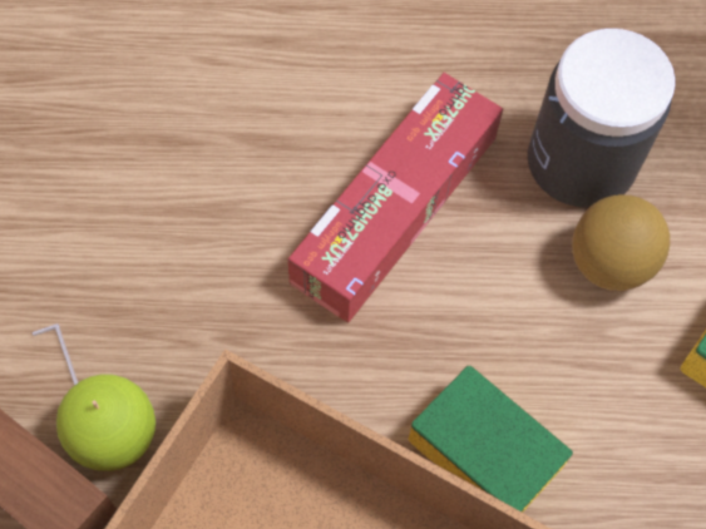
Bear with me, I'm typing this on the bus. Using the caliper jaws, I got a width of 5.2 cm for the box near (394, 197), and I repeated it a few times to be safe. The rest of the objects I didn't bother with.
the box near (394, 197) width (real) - 5.2 cm
